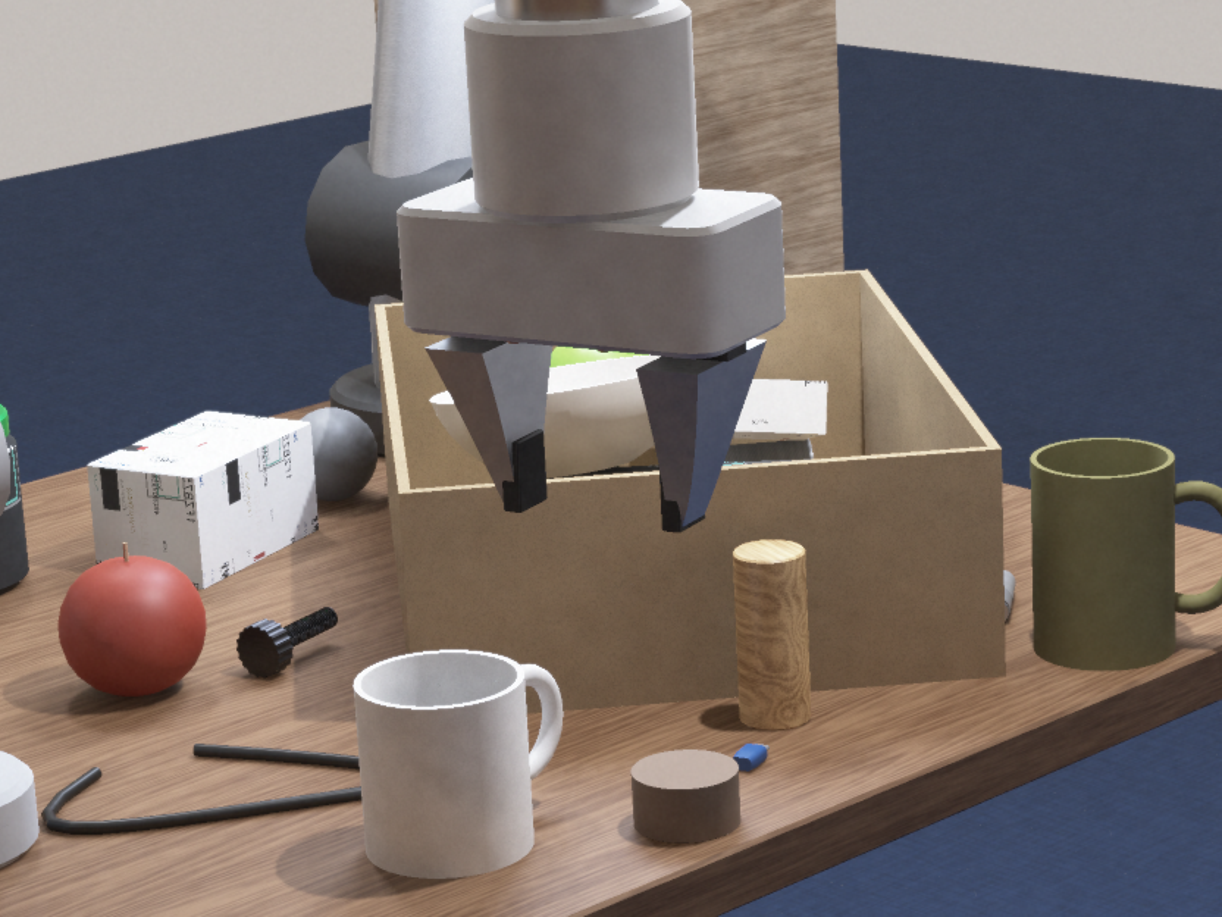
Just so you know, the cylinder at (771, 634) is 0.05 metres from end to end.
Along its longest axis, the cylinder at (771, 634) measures 0.05 metres.
